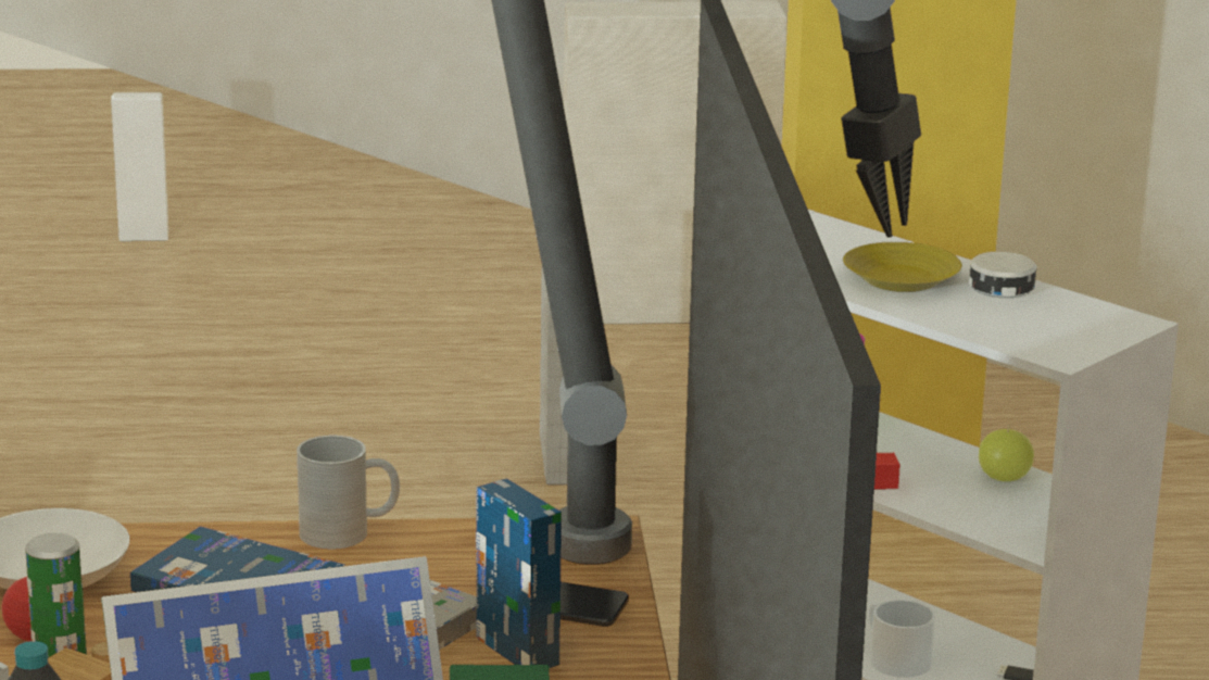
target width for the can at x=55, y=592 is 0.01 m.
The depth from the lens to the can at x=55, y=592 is 2.75 m.
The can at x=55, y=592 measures 0.05 m across.
